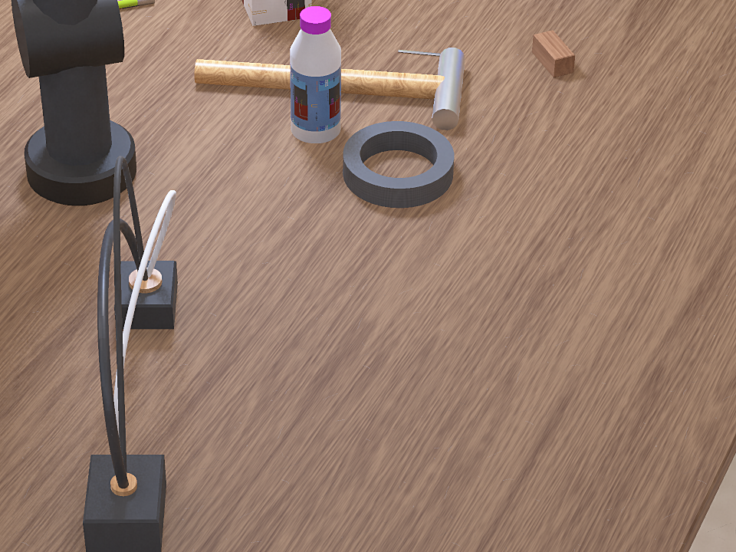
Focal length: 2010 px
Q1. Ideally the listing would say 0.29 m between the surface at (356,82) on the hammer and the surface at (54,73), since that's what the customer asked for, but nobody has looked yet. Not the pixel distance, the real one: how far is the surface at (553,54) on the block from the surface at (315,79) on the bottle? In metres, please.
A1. about 0.28 m

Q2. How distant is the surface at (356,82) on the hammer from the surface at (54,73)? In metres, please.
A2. about 0.35 m

